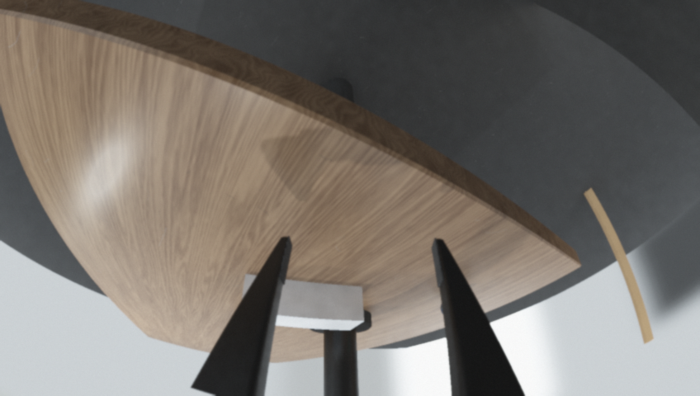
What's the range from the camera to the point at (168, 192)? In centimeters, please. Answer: 14.4 cm
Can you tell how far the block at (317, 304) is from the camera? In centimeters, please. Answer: 24.1 cm
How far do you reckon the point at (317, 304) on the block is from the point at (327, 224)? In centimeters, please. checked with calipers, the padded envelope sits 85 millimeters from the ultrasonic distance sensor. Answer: 10.8 cm
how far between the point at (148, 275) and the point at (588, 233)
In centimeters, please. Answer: 259.2 cm
